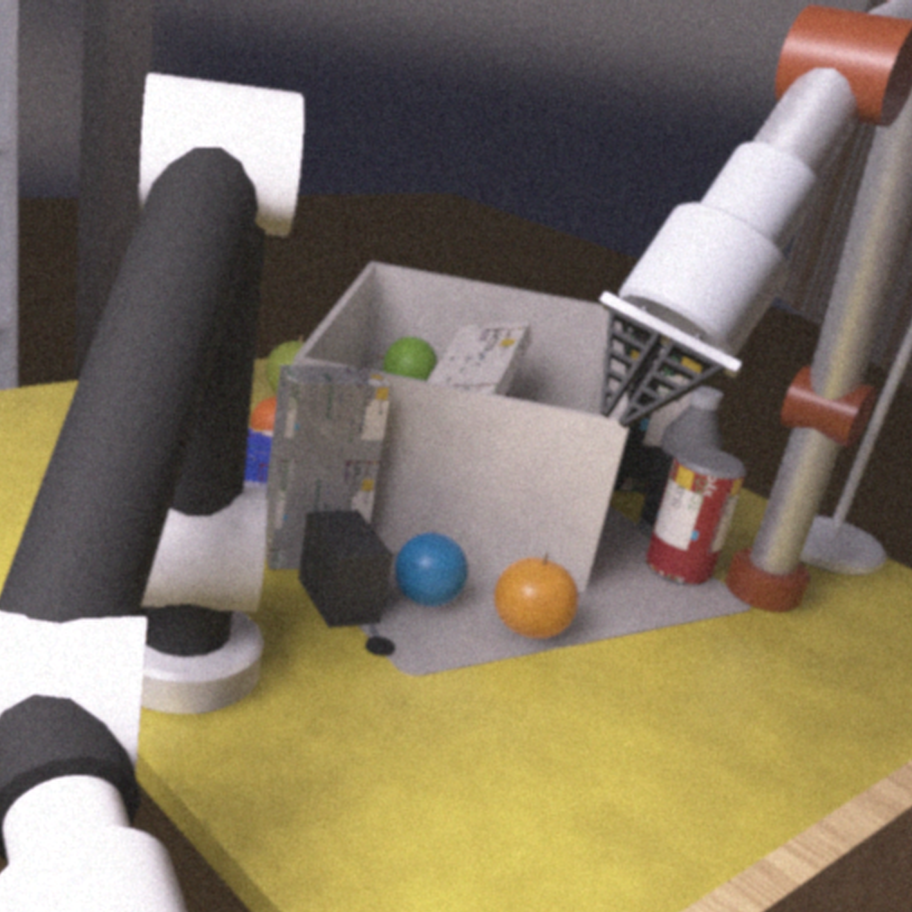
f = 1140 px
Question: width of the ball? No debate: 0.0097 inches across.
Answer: Roughly 2.4 inches. The 0.0097 inches figure must have the wrong number or unit.

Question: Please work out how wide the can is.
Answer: approx. 2.5 inches

